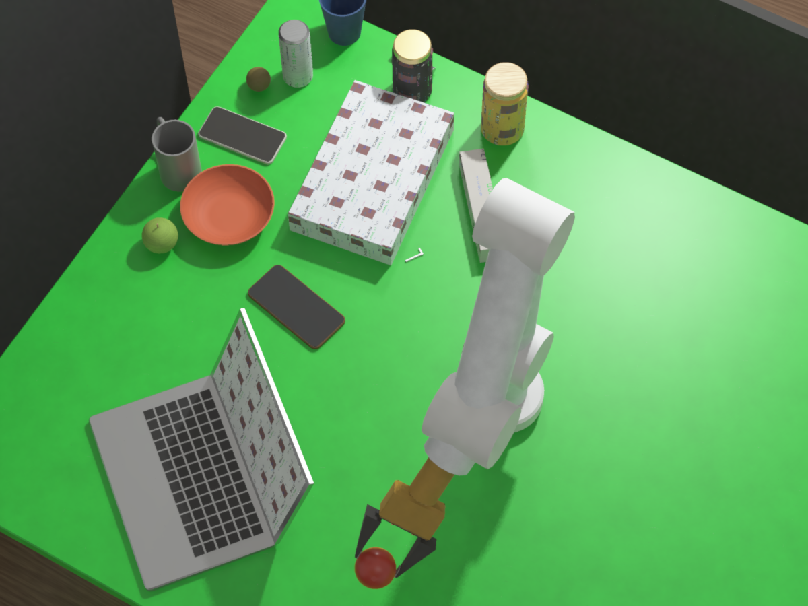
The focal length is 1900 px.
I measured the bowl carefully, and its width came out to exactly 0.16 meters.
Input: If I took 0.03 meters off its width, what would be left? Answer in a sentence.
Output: Going by the figure you gave, it's 0.13 meters.
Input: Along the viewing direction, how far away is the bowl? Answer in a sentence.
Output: That's 3.3 meters.
